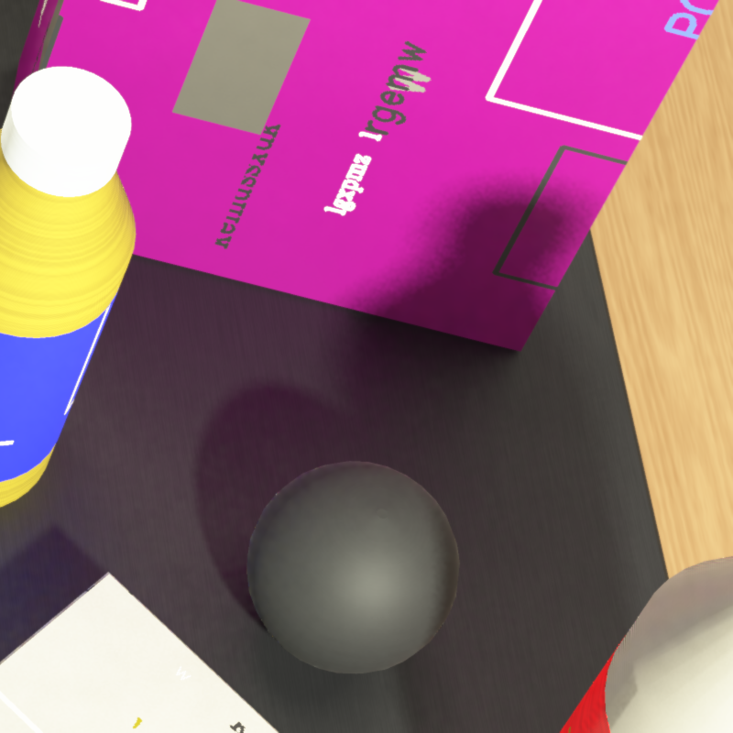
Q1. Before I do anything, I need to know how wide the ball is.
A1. Around 2.2 inches.

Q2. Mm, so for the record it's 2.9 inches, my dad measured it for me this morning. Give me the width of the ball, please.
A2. 2.9 inches.

